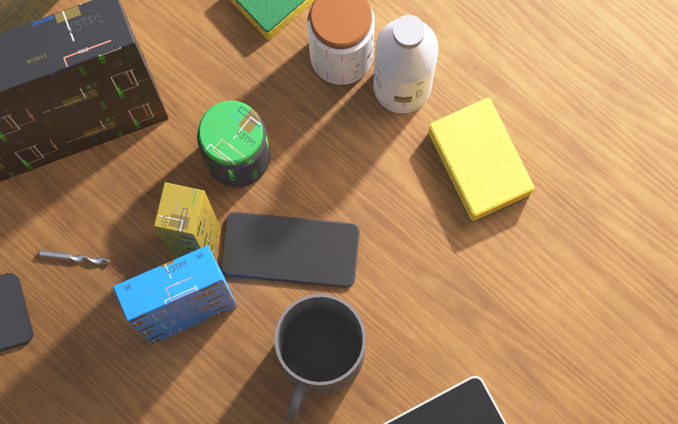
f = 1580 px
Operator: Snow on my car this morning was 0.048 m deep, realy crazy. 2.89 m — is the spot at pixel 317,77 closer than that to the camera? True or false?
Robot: True.
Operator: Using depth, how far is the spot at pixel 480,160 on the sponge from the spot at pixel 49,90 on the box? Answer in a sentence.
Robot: The vector from the spot at pixel 480,160 on the sponge to the spot at pixel 49,90 on the box has a length of 0.46 m.
